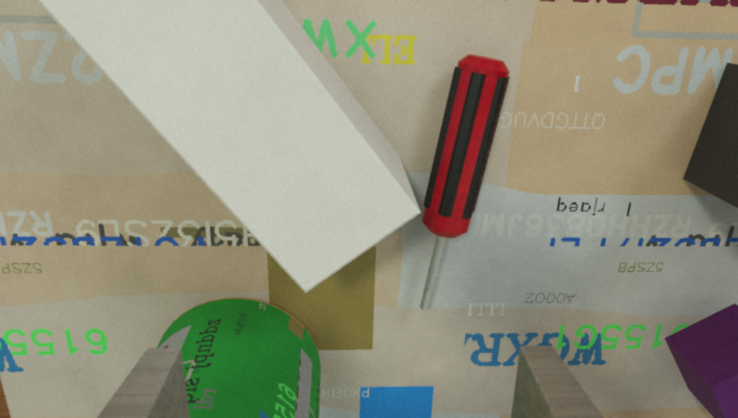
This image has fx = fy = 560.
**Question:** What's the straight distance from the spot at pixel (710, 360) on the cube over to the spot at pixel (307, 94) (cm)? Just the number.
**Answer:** 21.3

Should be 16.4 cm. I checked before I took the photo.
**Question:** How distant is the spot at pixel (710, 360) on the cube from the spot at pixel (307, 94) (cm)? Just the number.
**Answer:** 16.4

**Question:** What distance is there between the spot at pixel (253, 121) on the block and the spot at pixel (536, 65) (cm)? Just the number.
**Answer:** 9.2

